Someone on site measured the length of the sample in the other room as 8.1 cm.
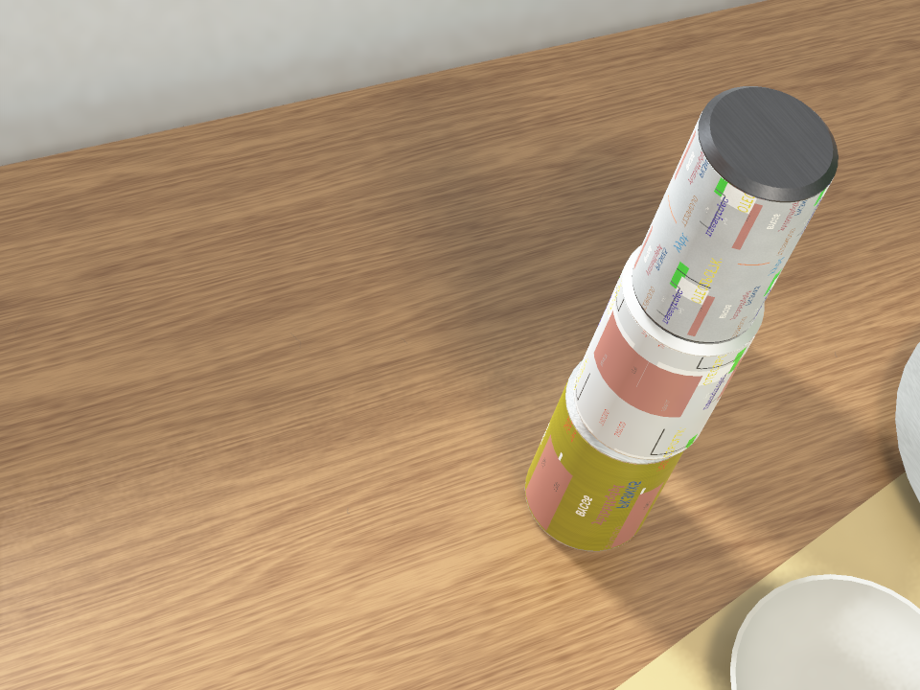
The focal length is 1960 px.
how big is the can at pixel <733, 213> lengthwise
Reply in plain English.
Roughly 13.1 cm.

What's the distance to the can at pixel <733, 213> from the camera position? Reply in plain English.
It's 87.1 cm away.

